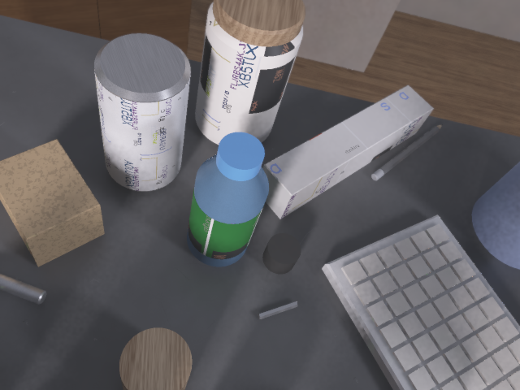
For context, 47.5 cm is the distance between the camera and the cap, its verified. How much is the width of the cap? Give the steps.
Depth ≈ 47.5 cm (given)
Edge pixels: (266, 246), (296, 261)
Apparent size = √((296 − 266)² + (261 − 246)²) = 34 px
Focal length ≈ 490 px
Real size = depth × apparent size / focal length = 47.5 × 34 / 490 = 3.3 cm
